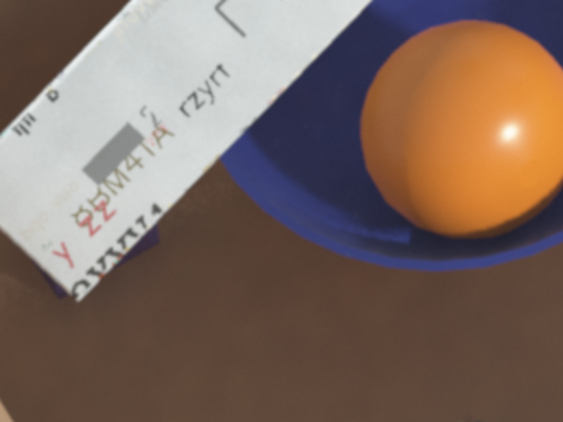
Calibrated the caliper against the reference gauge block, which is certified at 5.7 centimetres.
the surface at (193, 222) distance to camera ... 70.5 centimetres.
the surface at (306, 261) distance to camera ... 69.6 centimetres.
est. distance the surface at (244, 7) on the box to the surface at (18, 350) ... 18.3 centimetres.
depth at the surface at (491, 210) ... 57.3 centimetres.
